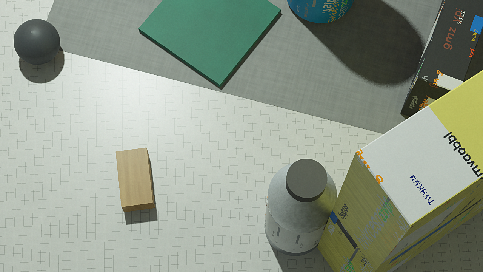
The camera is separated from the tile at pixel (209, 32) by 84.4 cm.
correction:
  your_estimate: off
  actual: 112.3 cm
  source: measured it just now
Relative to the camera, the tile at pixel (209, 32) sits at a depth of 112.3 cm.
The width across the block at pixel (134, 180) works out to 3.8 cm.
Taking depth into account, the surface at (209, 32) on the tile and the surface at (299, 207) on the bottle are 33.3 cm apart.
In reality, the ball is 5.6 cm wide.
